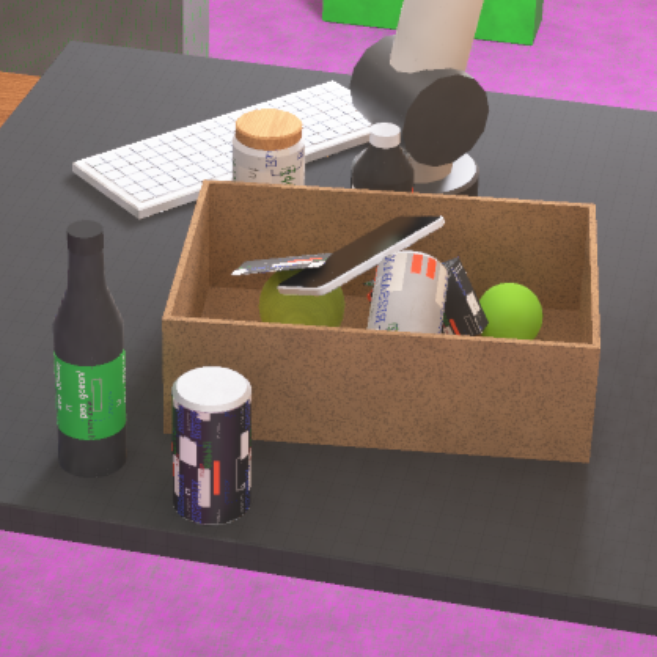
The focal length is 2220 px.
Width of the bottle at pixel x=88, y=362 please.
0.2ft
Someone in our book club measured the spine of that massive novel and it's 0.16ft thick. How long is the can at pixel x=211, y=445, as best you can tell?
0.4ft
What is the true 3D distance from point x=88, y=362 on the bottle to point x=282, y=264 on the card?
0.9ft
